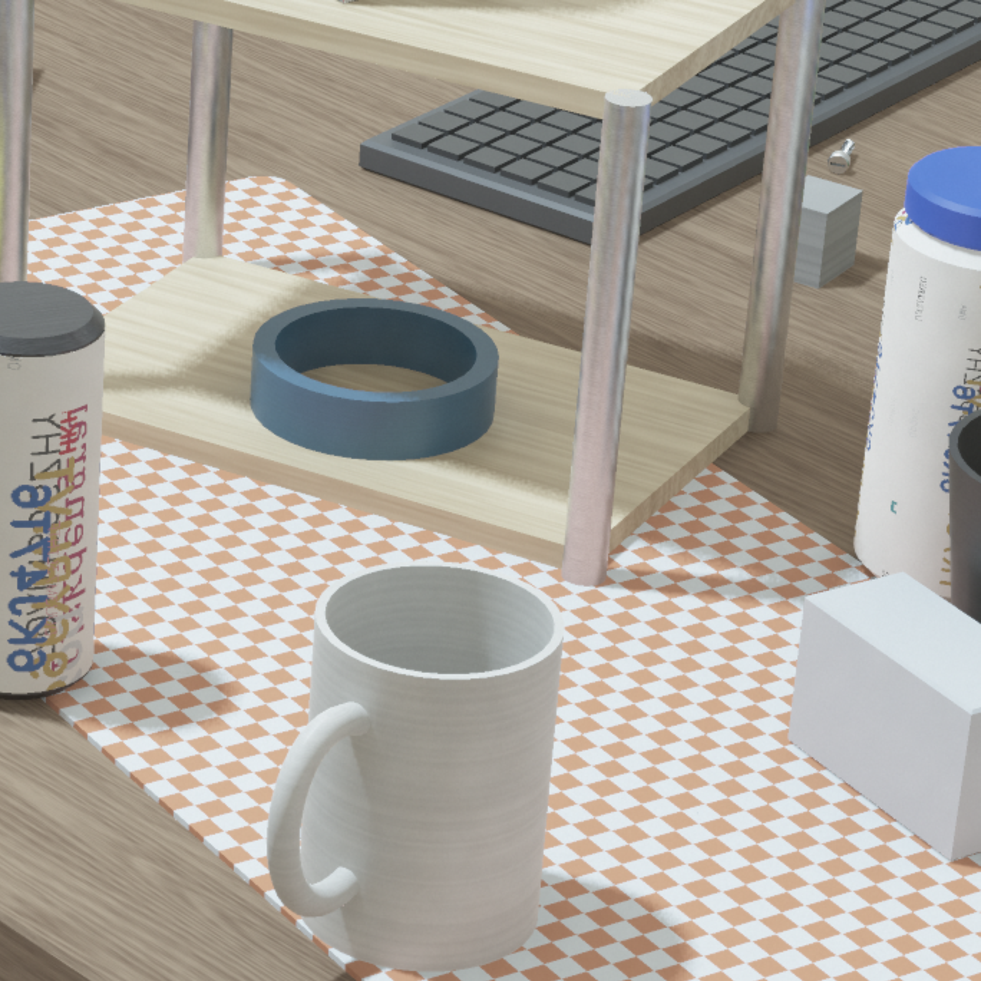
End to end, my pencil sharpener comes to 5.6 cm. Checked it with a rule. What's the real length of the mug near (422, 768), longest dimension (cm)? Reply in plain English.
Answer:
The true length of the mug near (422, 768), not its pixel size, is 13 cm.
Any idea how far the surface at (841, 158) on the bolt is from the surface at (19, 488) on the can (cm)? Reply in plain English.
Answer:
Straight-line distance, the surface at (841, 158) on the bolt to the surface at (19, 488) on the can: 61 cm.
